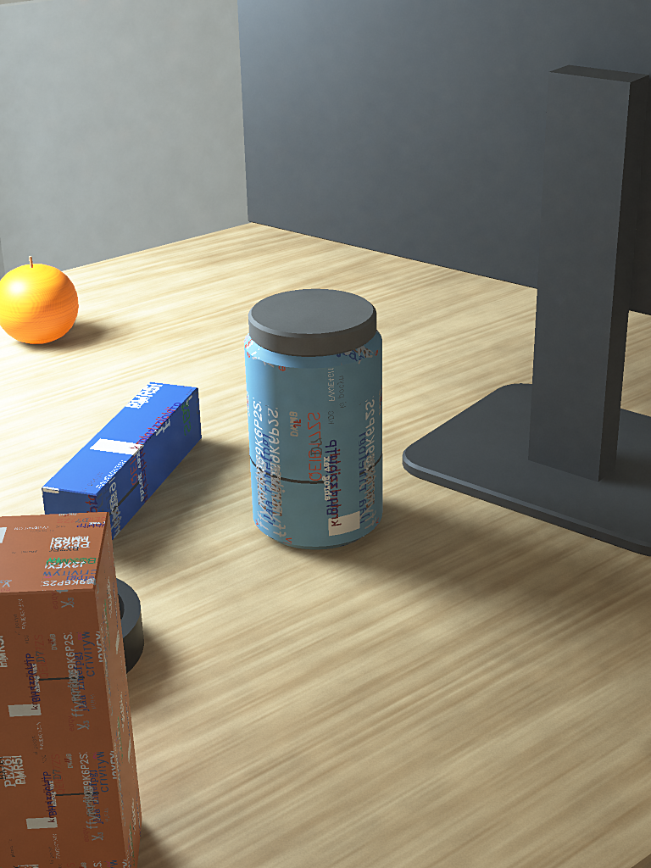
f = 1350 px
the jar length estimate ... 6.5in
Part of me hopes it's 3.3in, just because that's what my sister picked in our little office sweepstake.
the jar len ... 6.5in
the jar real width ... 3.3in
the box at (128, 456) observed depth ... 35.3in
